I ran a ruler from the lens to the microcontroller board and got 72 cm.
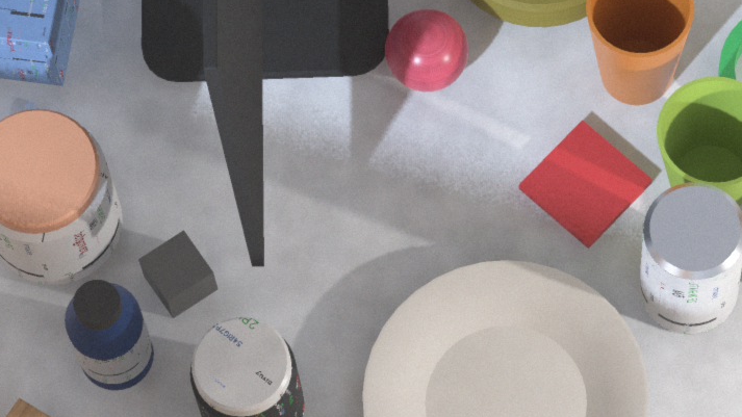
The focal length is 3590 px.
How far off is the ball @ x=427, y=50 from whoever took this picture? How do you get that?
Actual size ≈ 5.5 cm
Edges: (385, 50), (467, 50)
Size in pixels = 467 - 385 = 82 px
Distance = focal length * actual size / size in pixels = 3590 * 5.5 / 82 = 240.8 cm
